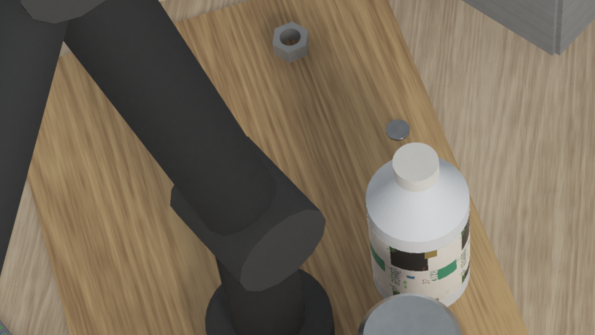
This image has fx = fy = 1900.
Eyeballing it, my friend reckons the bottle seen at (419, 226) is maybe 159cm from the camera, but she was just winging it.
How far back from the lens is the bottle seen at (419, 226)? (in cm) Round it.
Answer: 125
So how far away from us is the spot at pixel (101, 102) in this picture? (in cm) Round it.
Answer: 146
